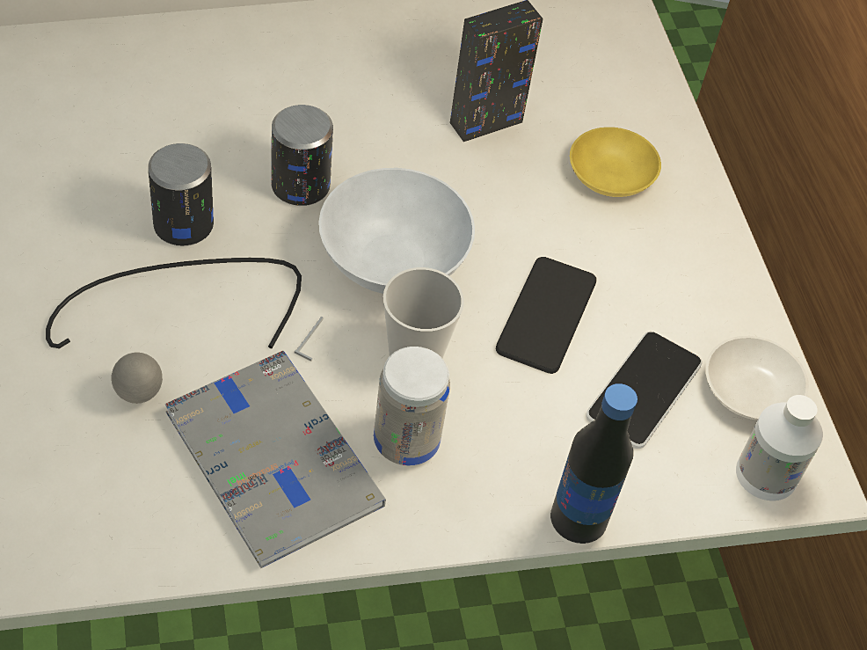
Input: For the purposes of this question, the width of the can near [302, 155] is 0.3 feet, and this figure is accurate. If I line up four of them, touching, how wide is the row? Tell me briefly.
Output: It works out to 1.2 feet.
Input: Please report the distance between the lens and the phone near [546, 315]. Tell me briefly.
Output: That's 7.2 feet.
